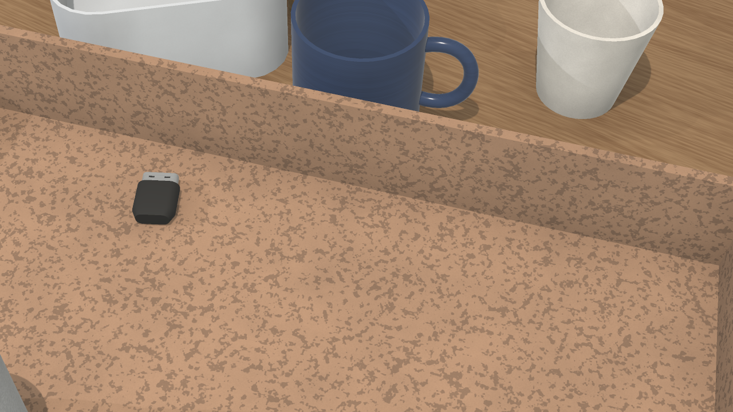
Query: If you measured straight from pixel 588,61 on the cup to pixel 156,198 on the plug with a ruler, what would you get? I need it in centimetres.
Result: 29.4 centimeters
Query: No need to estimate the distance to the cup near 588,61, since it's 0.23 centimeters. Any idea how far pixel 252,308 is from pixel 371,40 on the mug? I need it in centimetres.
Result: 22.5 centimeters
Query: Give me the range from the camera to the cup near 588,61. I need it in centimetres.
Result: Roughly 64.5 centimeters. The 0.23 centimeters figure must have the wrong number or unit.
